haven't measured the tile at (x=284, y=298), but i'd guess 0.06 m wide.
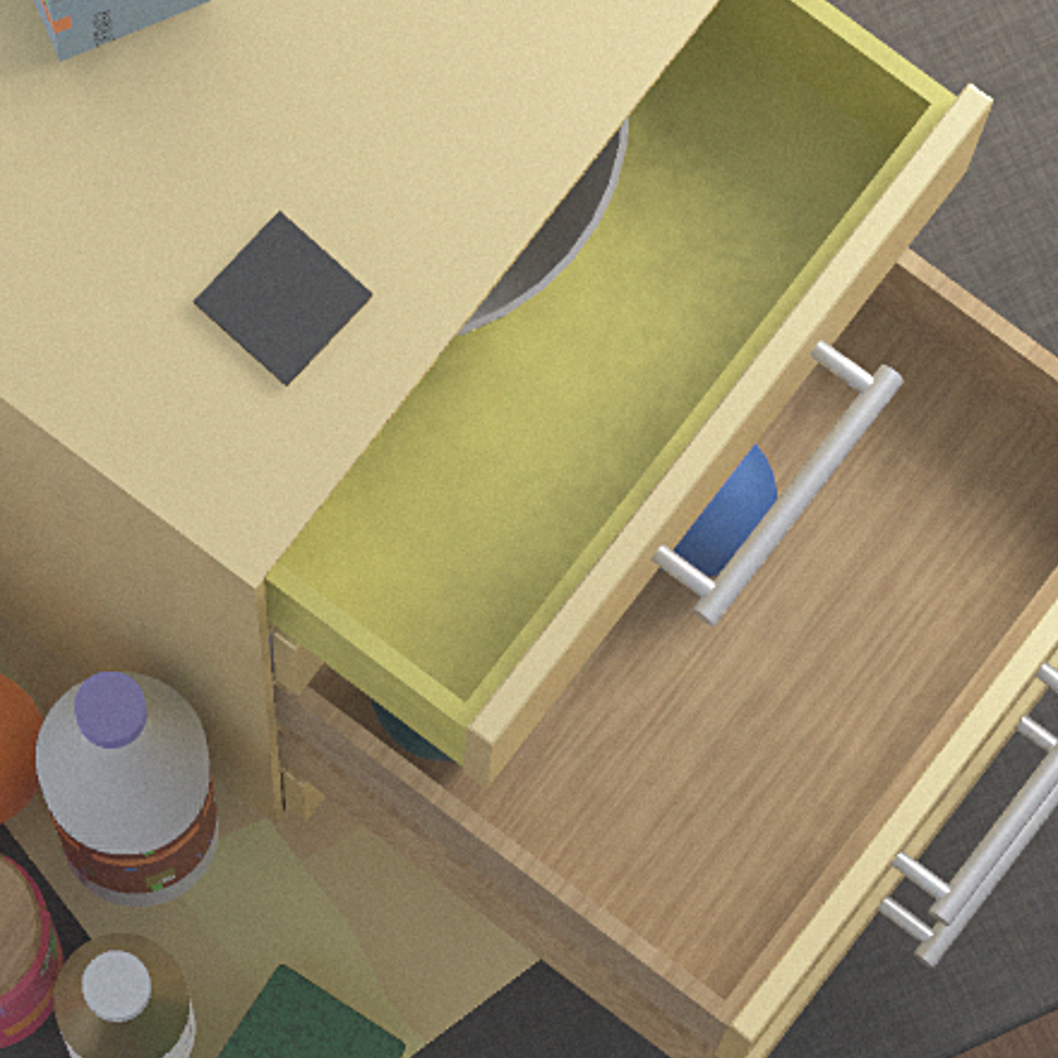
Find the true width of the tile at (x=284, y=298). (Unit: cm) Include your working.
Depth ≈ 202.4 cm
Edges: (237, 254), (329, 341)
Span in pixels = √((329 - 237)² + (341 - 254)²) = 127 px
Focal length ≈ 5310 px
True span = depth × span in pixels / focal length = 202.4 × 127 / 5310 = 4.8 cm
